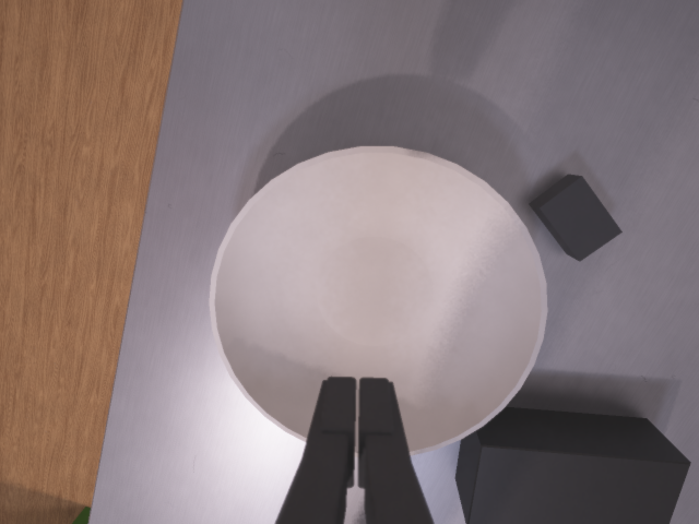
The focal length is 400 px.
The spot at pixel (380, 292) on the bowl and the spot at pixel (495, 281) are 6.8 cm apart.
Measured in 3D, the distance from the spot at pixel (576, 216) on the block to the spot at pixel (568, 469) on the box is 14.7 cm.
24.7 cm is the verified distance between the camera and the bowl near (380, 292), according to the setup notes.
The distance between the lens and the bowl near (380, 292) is 24.7 cm.
